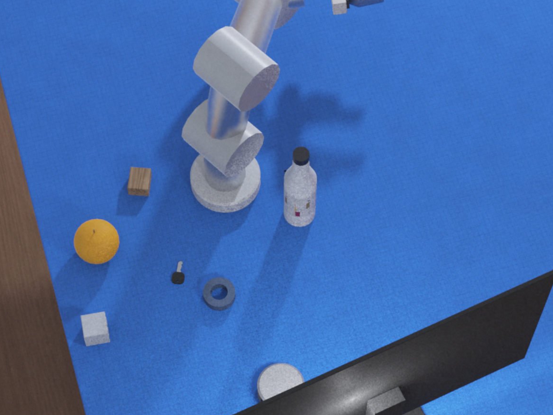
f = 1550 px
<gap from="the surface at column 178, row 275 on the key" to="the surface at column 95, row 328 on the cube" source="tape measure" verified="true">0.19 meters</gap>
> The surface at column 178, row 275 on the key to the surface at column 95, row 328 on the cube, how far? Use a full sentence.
The direct distance between the surface at column 178, row 275 on the key and the surface at column 95, row 328 on the cube works out to 0.19 meters.
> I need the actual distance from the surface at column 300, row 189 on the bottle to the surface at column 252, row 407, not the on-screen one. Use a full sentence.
As the crow flies, the surface at column 300, row 189 on the bottle to the surface at column 252, row 407 is 0.61 meters.
